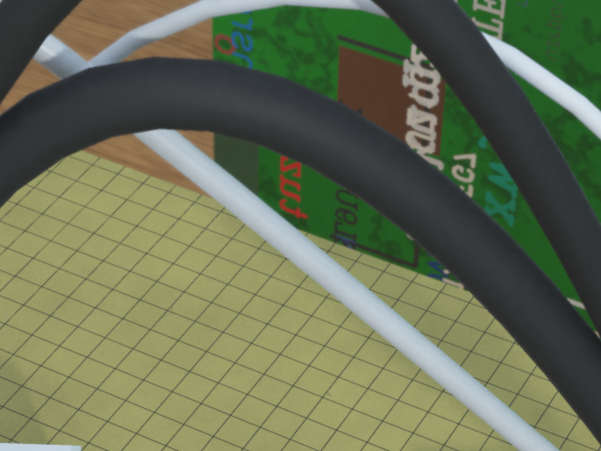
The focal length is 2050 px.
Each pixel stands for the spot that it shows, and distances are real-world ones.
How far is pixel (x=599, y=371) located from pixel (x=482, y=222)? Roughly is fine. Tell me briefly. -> Looks like 4 centimeters.
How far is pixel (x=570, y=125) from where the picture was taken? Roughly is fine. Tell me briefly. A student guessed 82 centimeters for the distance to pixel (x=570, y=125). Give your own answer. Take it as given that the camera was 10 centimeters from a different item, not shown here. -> Around 89 centimeters.
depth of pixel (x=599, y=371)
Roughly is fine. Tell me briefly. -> Pixel (x=599, y=371) sits about 39 centimeters away.
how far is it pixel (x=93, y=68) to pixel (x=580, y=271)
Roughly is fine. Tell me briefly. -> Estimated: 9 centimeters.
